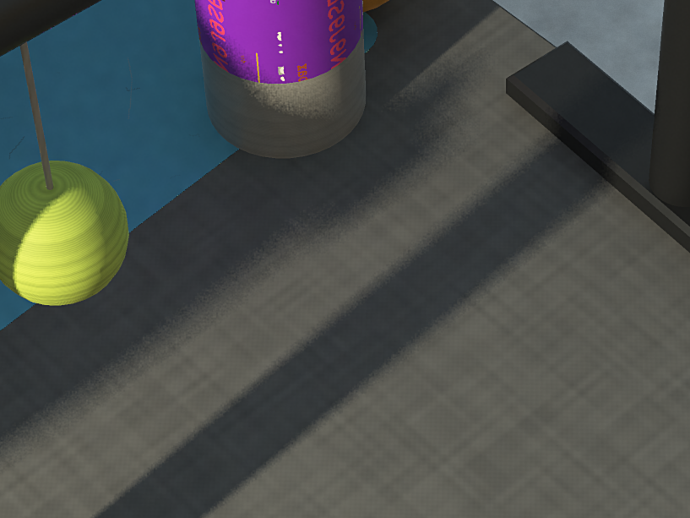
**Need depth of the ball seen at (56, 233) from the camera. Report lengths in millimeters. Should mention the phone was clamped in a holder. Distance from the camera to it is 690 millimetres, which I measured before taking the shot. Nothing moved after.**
690

